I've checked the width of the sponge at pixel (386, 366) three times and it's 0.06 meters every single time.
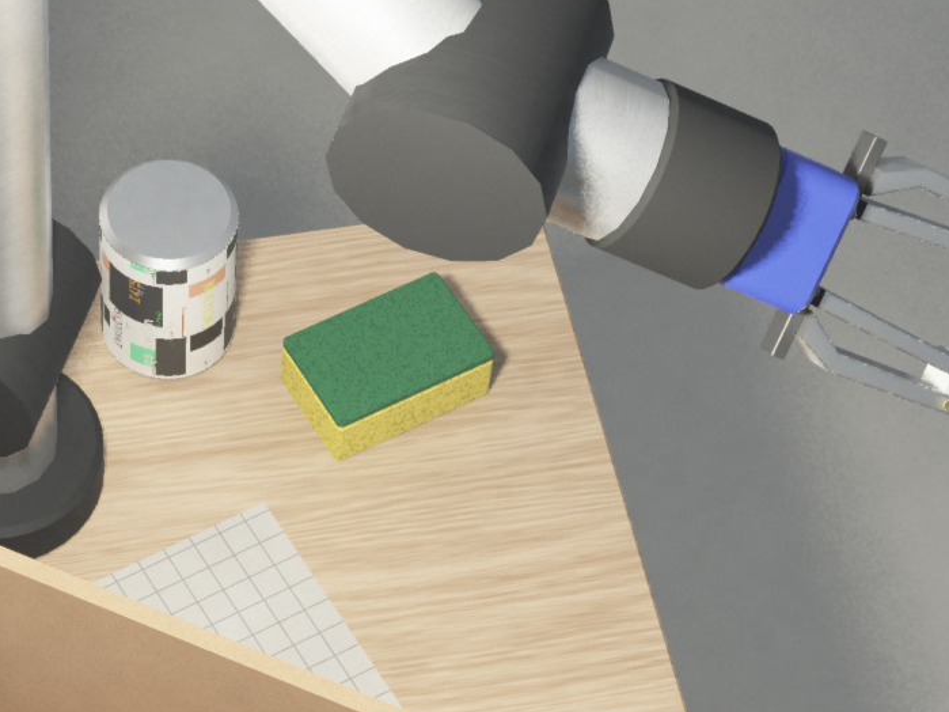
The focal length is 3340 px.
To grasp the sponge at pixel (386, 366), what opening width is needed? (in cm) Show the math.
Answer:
Real size = 6.0 cm (from the question)
Answer: 6.0 cm
